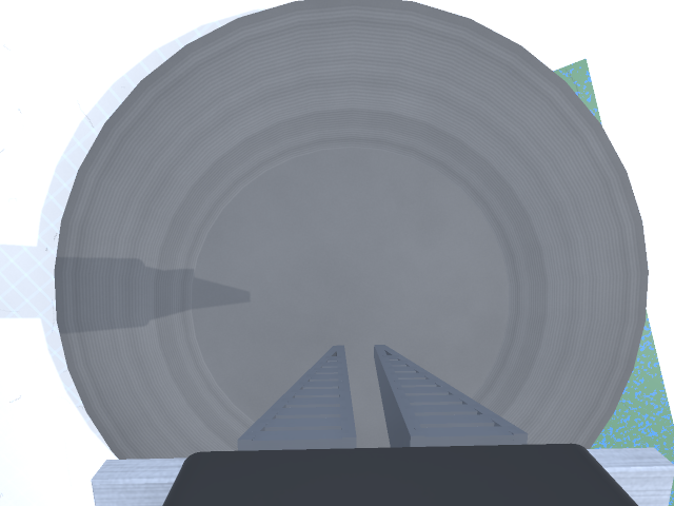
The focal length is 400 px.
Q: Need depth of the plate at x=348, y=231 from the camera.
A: 18.4 cm
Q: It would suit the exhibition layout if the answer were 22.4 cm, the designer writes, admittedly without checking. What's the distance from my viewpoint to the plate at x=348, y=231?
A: 18.4 cm
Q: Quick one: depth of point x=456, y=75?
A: 16.2 cm
